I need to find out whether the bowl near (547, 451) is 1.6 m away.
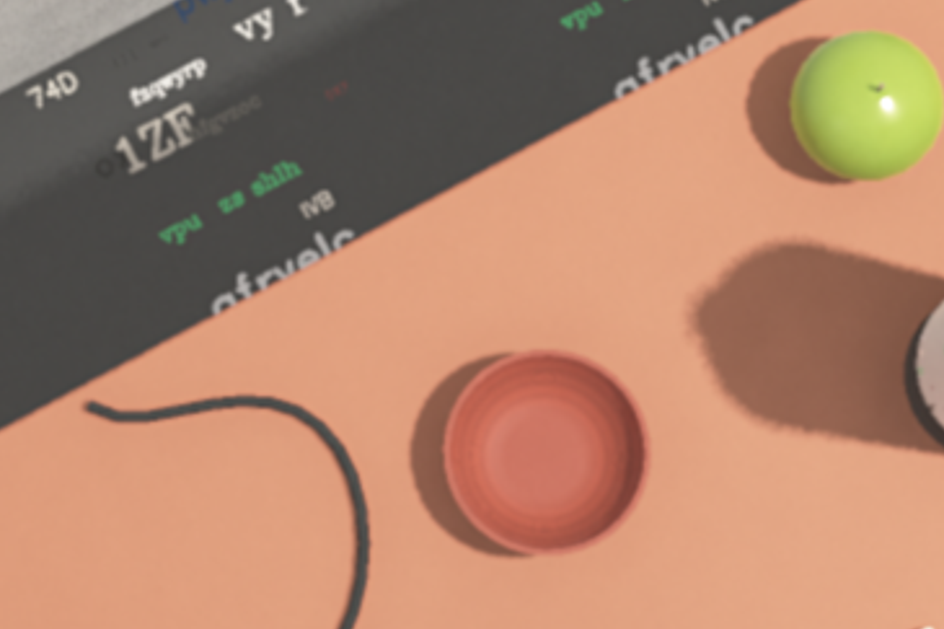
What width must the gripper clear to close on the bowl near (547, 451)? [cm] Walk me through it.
Depth ≈ 157.3 cm
Endpoints: (446, 452), (650, 452)
Size in the image = 650 - 446 = 204 px
Focal length ≈ 3120 px
True size = depth * size in the image / focal length = 157.3 * 204 / 3120 = 10.3 cm
